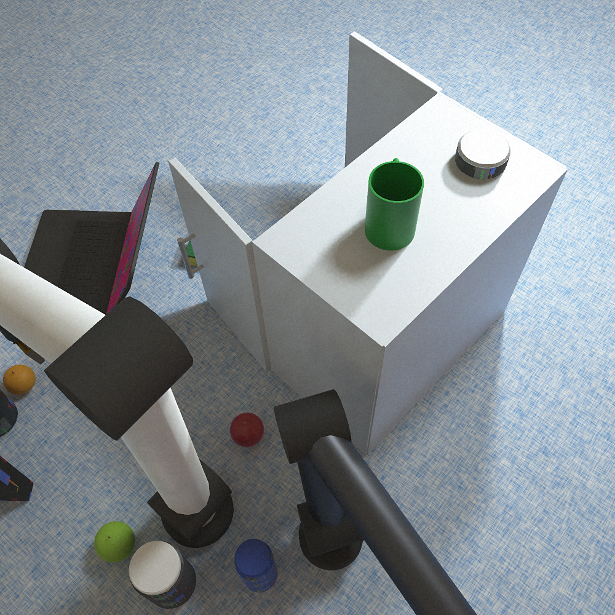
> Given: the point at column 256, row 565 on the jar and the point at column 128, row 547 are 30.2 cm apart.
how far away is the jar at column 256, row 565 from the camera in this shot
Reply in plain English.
The camera is 122.9 cm from the jar at column 256, row 565.
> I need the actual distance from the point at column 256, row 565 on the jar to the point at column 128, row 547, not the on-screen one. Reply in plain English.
Straight line: 30.2 cm.
